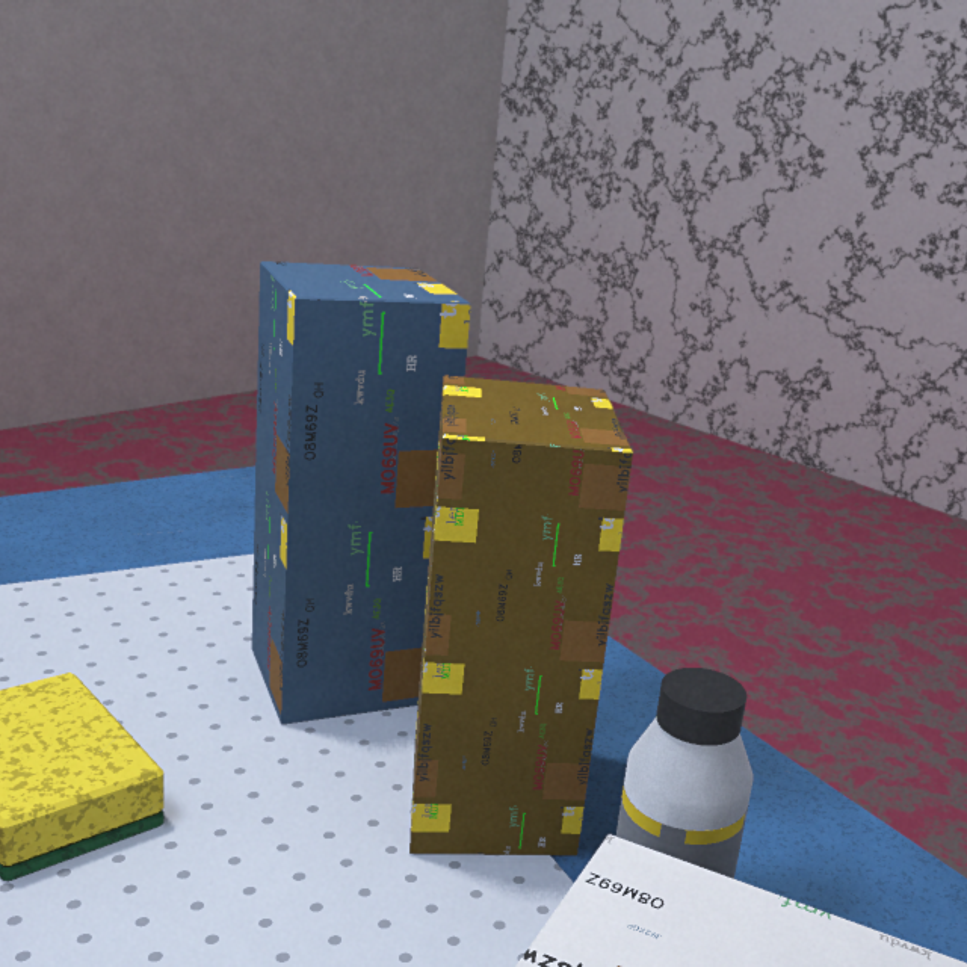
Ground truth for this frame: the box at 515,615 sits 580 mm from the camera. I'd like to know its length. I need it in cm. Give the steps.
Distance from the camera = 58.0 cm (your figure)
Edges: (503, 854), (540, 384)
Size in pixels = sqrt((540 - 503)^2 + (854 - 384)^2) = 471 px
Focal length ≈ 1150 px
Real size = distance from the camera * size in pixels / focal length = 58.0 * 471 / 1150 = 23.8 cm
